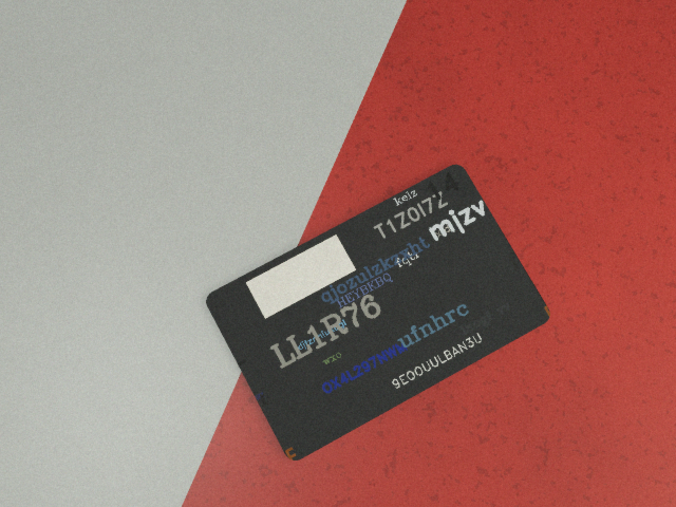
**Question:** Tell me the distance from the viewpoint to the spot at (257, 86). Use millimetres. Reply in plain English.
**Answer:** The spot at (257, 86) sits about 305 mm away.

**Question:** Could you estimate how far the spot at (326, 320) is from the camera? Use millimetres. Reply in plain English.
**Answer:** I'd say 289 mm.

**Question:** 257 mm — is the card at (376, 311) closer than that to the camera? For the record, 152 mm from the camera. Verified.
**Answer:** yes

